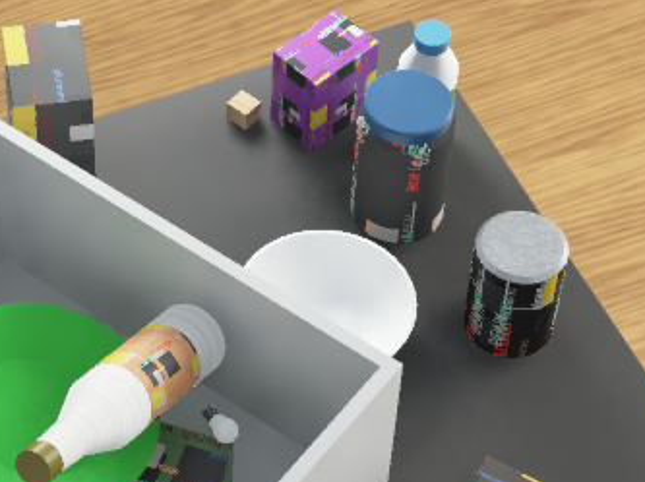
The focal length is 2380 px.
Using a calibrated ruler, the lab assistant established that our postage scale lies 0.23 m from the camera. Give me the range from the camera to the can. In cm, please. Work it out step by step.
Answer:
True size ≈ 12.5 cm
Endpoints: (503, 357), (527, 212)
Size in pixels = sqrt((527 - 503)^2 + (357 - 212)^2) = 147 px
Depth = focal length * true size / size in pixels = 2380 * 12.5 / 147 = 202.4 cm
